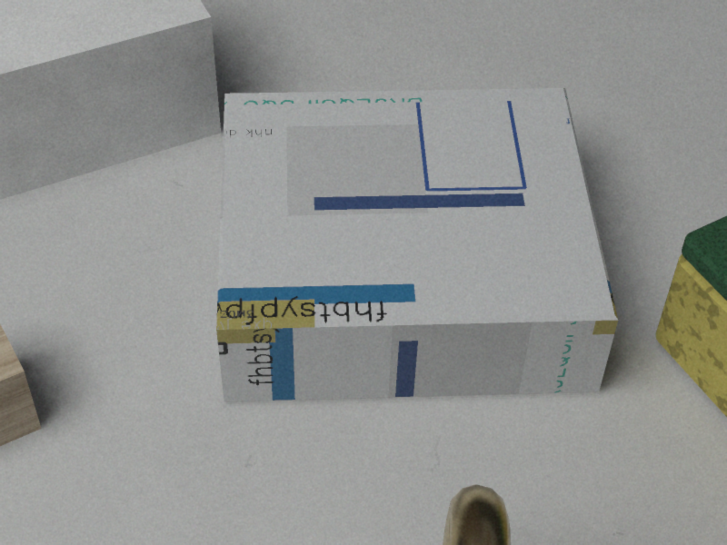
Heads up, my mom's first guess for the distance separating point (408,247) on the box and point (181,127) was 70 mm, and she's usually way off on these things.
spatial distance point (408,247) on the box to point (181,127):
93 mm
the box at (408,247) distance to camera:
303 mm
